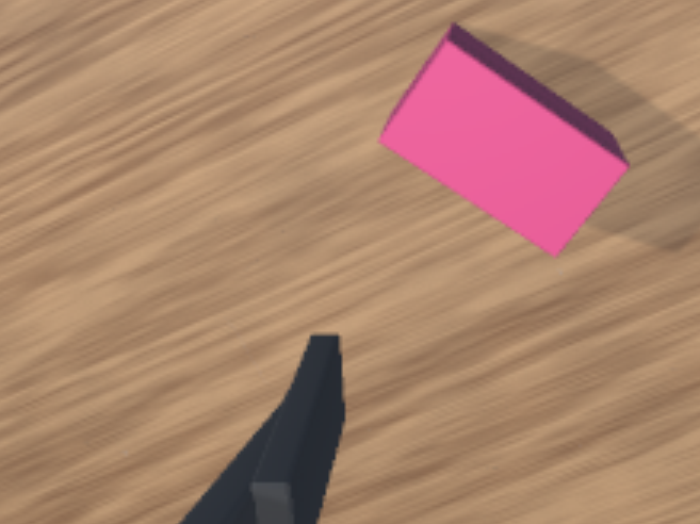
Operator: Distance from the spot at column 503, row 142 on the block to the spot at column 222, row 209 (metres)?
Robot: 0.129 m
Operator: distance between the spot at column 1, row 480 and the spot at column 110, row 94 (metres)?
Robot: 0.204 m
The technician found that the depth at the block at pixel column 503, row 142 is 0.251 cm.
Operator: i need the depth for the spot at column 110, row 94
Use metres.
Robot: 0.314 m
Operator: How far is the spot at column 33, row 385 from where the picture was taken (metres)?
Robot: 0.382 m
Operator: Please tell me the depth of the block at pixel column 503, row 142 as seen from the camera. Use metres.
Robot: Roughly 0.251 m. The 0.251 cm figure must have the wrong number or unit.
